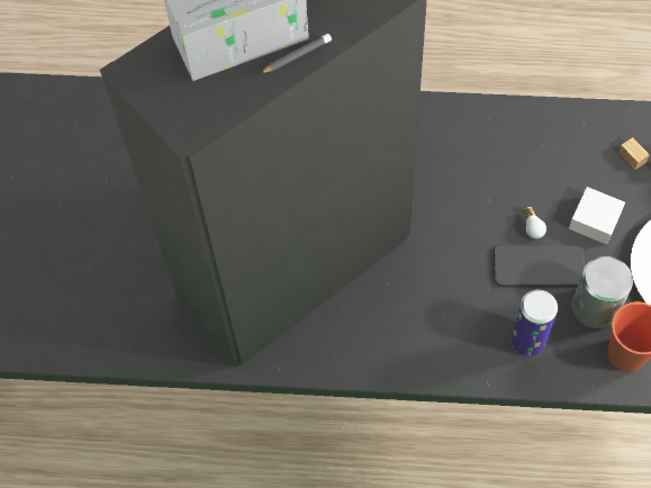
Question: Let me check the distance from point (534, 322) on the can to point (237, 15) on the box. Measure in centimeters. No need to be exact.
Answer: 69 cm

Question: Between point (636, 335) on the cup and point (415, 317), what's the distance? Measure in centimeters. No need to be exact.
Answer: 34 cm

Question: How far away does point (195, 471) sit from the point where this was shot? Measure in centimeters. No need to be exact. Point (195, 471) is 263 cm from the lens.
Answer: 263 cm

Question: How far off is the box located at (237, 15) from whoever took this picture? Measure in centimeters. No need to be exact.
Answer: 125 cm

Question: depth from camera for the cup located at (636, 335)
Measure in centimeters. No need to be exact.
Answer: 180 cm

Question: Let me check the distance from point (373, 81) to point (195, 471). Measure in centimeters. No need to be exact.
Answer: 143 cm

